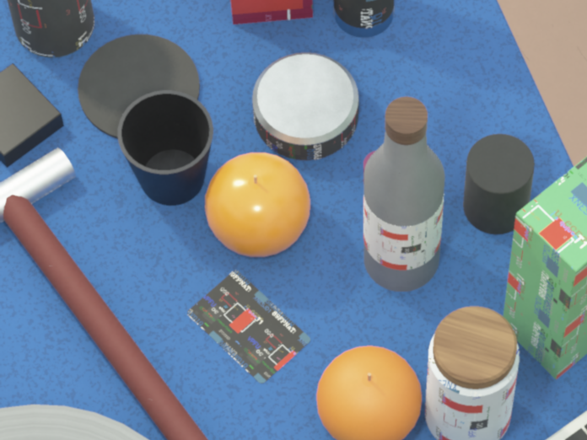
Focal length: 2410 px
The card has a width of 0.05 metres.
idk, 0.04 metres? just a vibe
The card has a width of 0.05 metres.
